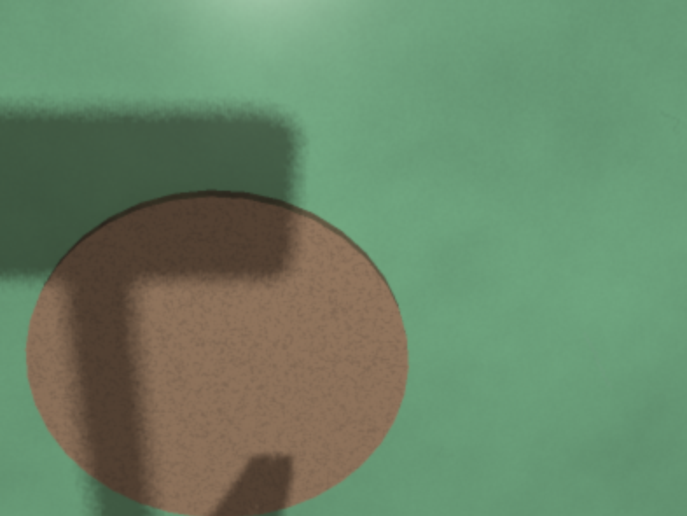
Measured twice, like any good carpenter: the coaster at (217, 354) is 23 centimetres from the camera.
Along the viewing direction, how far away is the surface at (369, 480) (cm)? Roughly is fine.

~26 centimetres

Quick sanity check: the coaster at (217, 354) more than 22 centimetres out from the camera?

yes

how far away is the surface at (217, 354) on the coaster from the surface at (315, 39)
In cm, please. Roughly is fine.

~8 centimetres

